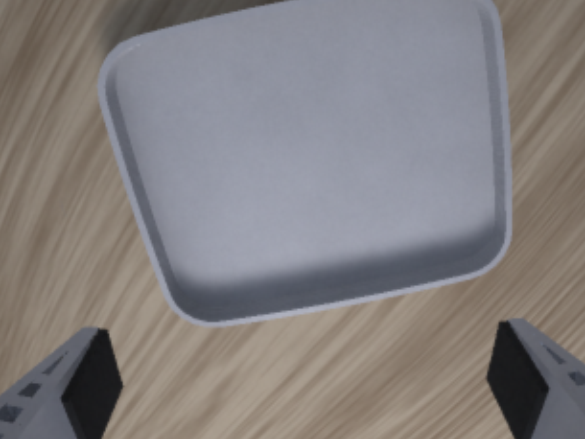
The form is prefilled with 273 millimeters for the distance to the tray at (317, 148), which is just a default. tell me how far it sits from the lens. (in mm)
Roughly 195 millimeters from the viewpoint.
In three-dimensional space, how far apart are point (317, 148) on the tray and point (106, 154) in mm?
roughly 91 millimeters
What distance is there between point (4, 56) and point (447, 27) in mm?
Straight line: 189 millimeters.
